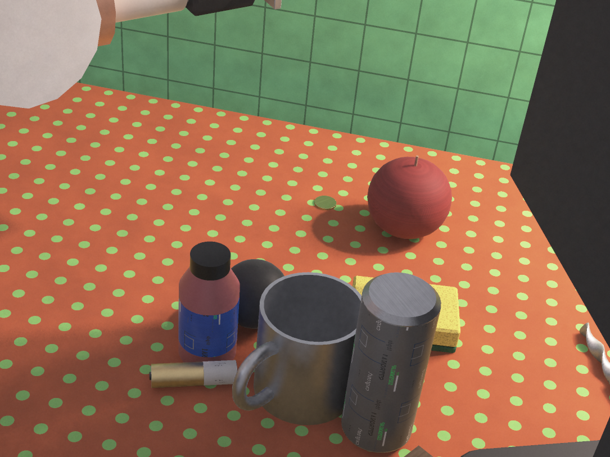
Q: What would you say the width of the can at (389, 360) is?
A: 51 mm
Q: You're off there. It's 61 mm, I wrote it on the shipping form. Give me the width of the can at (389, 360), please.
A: 61 mm
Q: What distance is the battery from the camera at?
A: 868 mm
